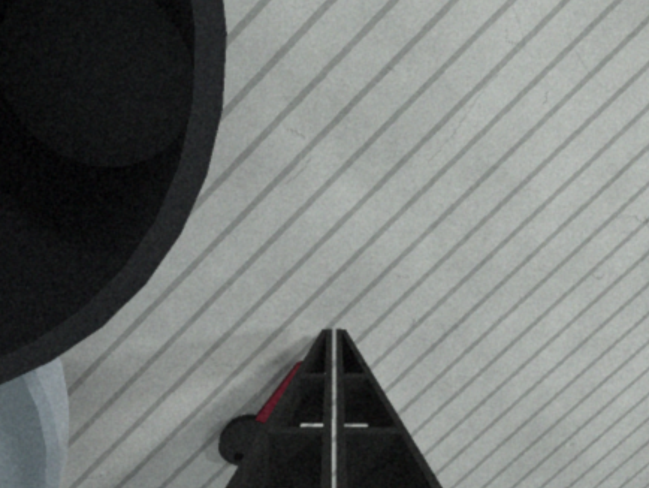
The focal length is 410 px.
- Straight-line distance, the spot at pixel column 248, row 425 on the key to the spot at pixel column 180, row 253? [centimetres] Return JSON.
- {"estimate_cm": 7.4}
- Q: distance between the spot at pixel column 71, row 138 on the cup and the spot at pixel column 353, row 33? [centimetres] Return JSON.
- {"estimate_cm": 9.1}
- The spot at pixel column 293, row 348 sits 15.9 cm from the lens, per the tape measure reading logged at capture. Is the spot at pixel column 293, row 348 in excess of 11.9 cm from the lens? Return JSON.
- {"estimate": true}
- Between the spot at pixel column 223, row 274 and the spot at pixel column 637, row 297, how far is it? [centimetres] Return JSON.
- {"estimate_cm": 17.7}
